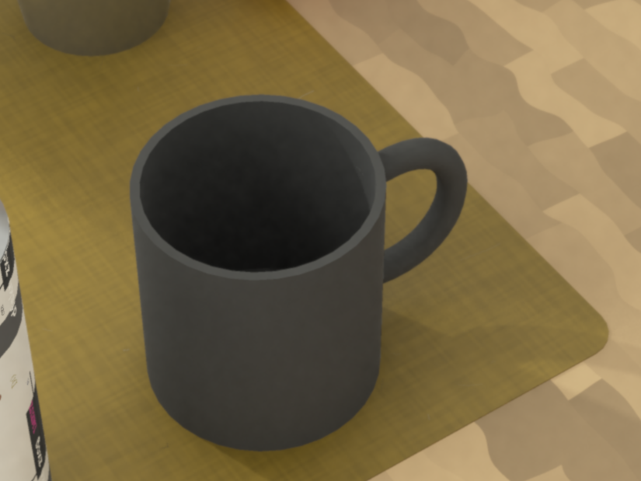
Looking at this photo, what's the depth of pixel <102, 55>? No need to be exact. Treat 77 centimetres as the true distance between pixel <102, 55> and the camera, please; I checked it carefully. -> 77 centimetres
